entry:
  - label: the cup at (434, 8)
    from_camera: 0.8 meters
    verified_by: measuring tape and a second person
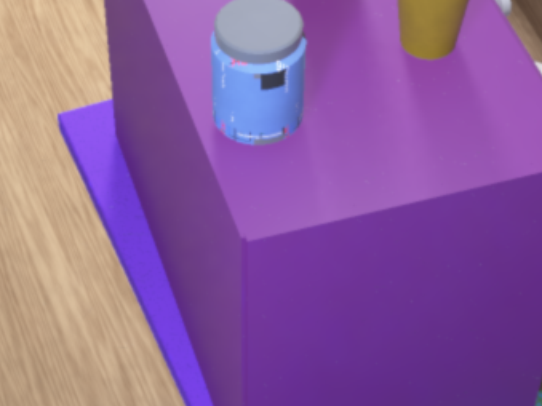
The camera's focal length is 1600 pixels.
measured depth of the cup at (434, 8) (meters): 0.8
